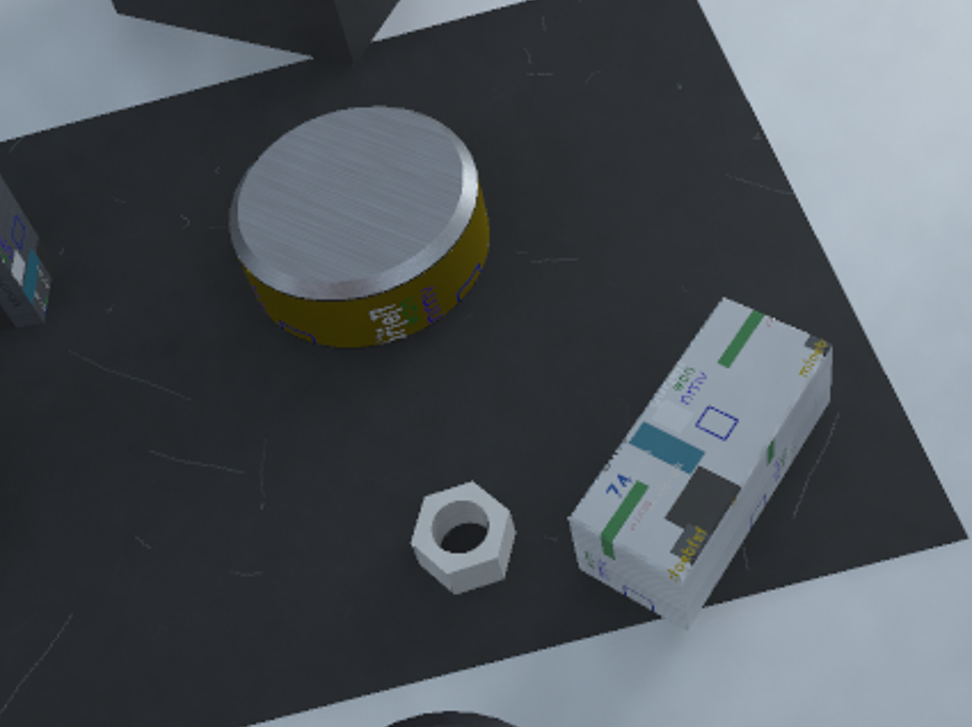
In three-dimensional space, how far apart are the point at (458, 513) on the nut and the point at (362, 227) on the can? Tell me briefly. That's roughly 9.8 centimeters.
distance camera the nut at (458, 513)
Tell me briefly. 41.1 centimeters or so.
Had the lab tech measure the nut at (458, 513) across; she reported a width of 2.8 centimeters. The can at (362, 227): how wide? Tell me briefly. 8.1 centimeters
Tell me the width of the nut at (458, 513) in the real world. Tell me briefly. 2.8 centimeters wide.
